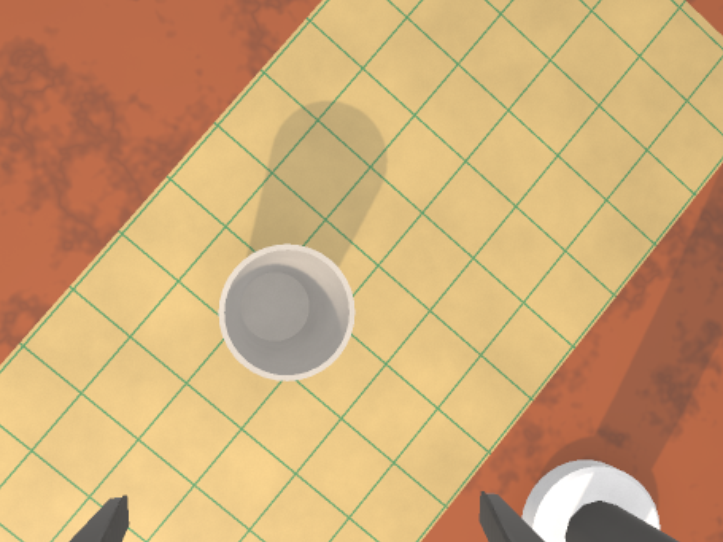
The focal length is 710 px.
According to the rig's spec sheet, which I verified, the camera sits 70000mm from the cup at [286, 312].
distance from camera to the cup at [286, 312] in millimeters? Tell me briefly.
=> It looks closer to 454mm, so I'd double-check that 70000mm.
